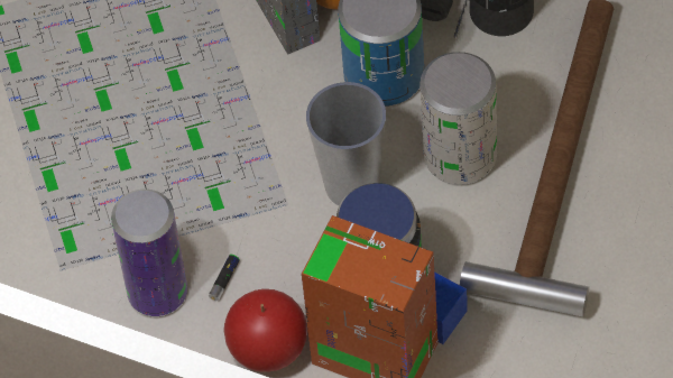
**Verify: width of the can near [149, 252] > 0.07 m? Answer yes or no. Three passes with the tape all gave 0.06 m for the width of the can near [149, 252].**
No.

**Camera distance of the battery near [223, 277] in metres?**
About 3.15 m.

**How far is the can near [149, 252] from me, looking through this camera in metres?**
About 3.03 m.

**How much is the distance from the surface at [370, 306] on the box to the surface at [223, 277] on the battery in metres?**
About 0.25 m.

